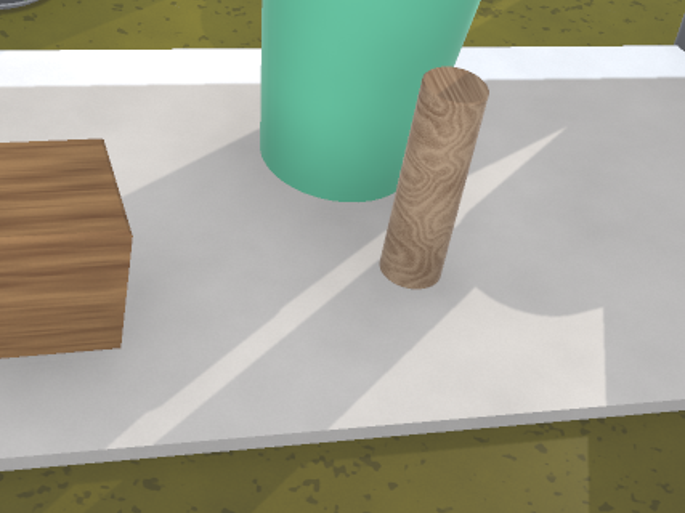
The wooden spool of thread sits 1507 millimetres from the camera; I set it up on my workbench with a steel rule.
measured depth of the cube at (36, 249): 440 millimetres
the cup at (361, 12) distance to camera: 491 millimetres
